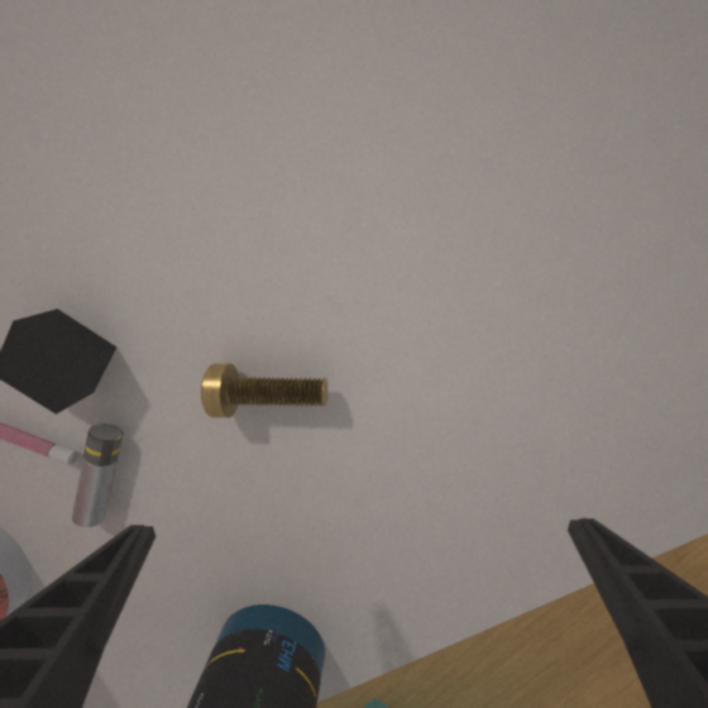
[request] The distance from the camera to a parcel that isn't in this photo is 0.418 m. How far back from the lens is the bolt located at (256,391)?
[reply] 0.186 m
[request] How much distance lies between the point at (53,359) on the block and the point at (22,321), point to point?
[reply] 0.019 m
